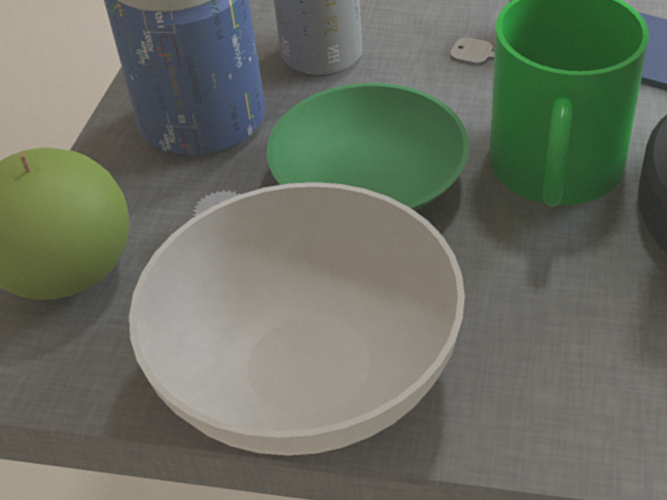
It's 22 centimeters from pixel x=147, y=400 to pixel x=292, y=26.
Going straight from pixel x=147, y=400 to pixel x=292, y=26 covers 22 centimeters.
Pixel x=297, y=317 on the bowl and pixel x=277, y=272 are 2 centimeters apart.
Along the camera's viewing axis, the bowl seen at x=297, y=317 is 44 centimeters out.
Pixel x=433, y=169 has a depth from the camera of 50 centimeters.
